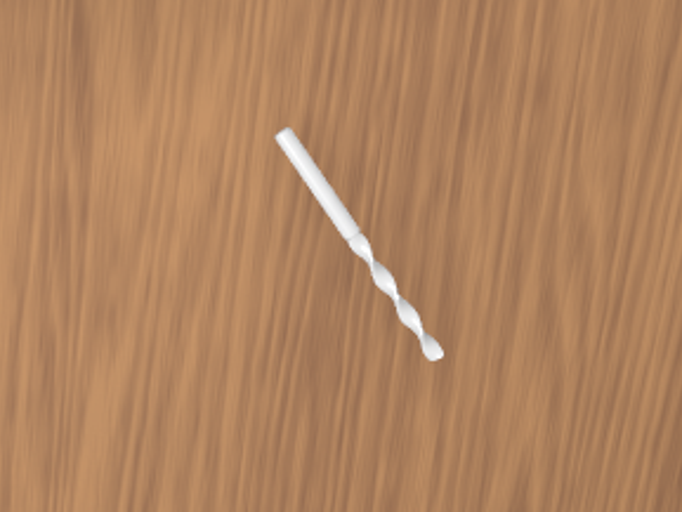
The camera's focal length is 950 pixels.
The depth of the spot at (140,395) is 0.184 metres.
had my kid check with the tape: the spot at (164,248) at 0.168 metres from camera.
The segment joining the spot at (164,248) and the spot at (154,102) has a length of 0.026 metres.
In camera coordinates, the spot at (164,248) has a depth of 0.168 metres.
